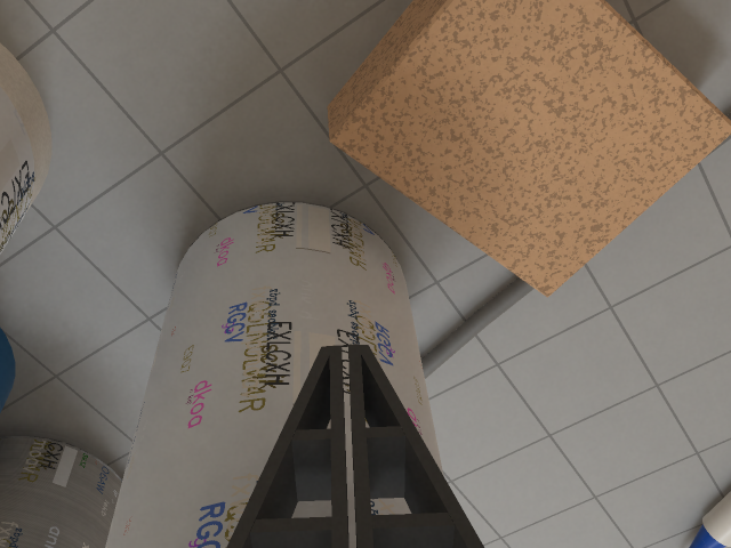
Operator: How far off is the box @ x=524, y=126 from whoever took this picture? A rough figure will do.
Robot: 0.17 m
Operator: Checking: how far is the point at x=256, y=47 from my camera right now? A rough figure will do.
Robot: 0.18 m
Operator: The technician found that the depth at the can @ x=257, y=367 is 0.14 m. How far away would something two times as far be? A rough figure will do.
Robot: 0.28 m
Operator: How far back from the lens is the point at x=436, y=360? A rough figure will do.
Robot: 0.22 m
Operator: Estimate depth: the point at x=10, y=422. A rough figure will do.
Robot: 0.23 m
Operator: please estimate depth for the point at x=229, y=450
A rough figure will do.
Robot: 0.12 m
